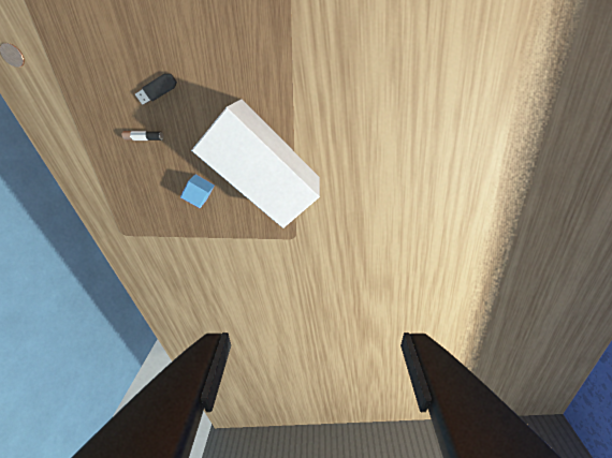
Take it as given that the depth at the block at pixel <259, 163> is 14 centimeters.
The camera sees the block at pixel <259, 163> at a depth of 14 centimeters.
